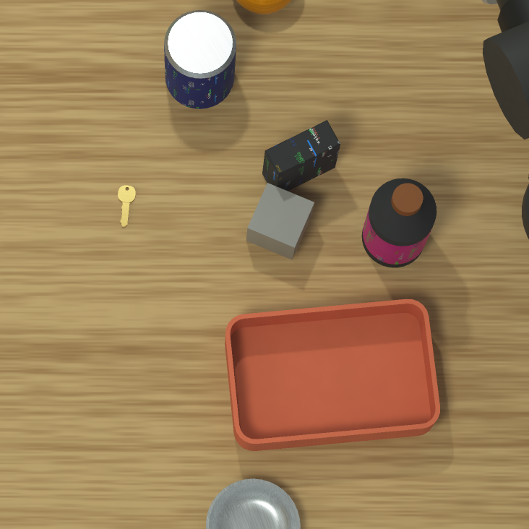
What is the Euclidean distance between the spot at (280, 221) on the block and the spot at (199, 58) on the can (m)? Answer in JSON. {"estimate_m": 0.19}
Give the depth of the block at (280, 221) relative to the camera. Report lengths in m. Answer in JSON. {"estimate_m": 2.24}
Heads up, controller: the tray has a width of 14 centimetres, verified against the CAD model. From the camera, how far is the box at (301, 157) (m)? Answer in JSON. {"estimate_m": 2.22}
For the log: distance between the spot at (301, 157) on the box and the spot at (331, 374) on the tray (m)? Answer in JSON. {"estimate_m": 0.23}
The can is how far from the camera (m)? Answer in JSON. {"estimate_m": 2.22}
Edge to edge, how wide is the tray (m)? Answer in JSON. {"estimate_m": 0.14}
